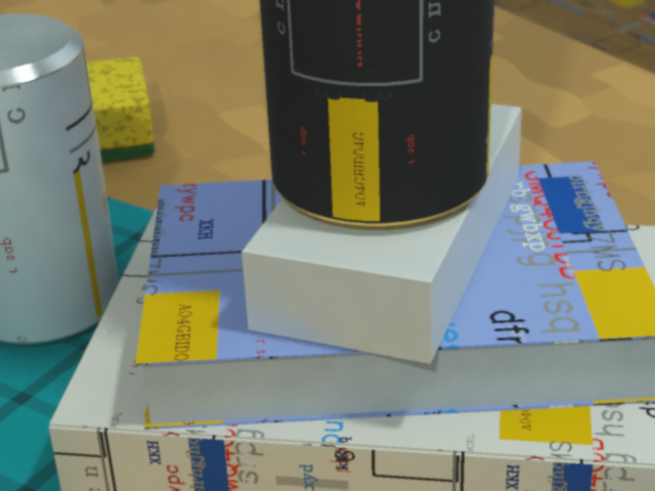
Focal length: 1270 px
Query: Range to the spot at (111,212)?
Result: 609 mm.
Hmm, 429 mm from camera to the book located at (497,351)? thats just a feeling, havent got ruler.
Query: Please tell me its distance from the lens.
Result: 412 mm.
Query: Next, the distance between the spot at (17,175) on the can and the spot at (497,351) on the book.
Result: 191 mm.
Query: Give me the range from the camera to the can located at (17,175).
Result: 472 mm.
